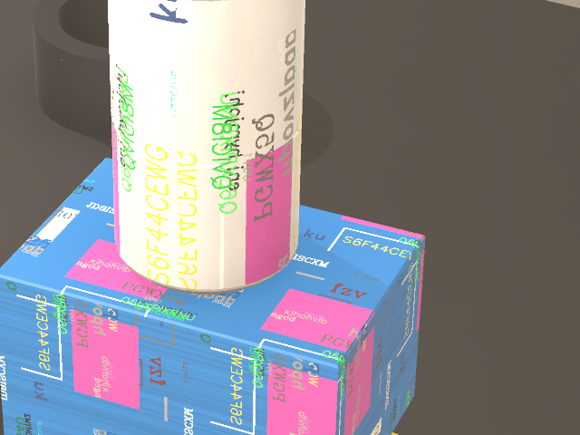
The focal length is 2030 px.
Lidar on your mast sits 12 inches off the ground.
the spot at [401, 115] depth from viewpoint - 44 inches
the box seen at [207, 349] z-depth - 28 inches
